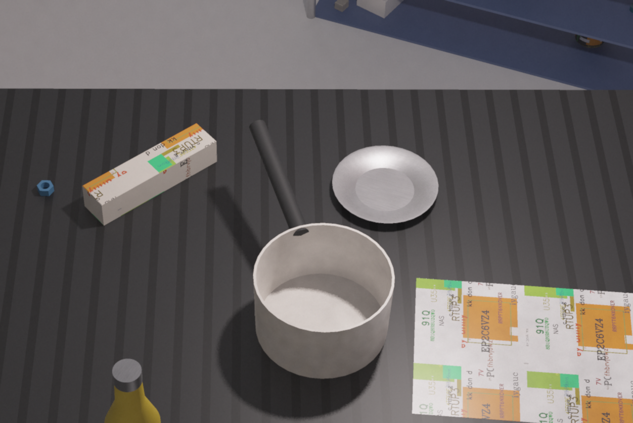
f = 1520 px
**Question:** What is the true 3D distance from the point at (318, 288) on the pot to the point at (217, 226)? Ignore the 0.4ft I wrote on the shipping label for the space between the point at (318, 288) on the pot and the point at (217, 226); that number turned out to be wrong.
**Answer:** 0.6ft

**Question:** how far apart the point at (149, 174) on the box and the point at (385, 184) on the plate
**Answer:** 1ft

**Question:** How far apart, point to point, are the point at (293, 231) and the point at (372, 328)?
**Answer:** 0.5ft

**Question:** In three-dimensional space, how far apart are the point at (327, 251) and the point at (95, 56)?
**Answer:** 4.9ft

